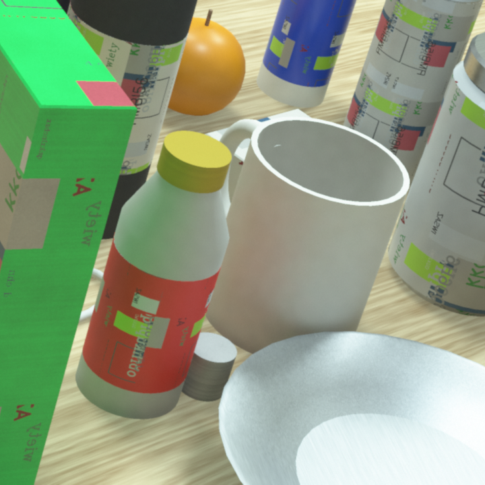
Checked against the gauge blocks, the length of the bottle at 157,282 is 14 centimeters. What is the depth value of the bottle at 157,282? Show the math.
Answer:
Real size ≈ 14.0 cm (from the question)
Endpoints: (120, 415), (201, 133)
Size in pixels = √((201 - 120)² + (415 - 133)²) = 293 px
Focal length ≈ 1820 px
Depth = focal length · real size / size in pixels = 1820 · 14.0 / 293 = 87.0 cm
